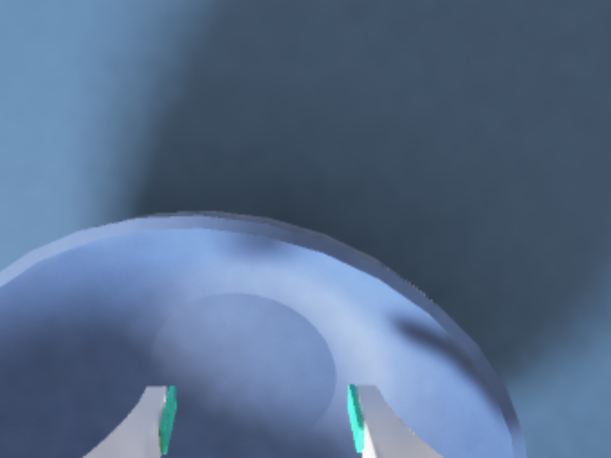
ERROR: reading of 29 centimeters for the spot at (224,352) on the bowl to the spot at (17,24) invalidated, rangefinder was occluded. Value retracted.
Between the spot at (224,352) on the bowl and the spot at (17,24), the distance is 12.3 centimeters.
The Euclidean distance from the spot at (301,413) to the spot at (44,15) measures 15.6 centimeters.
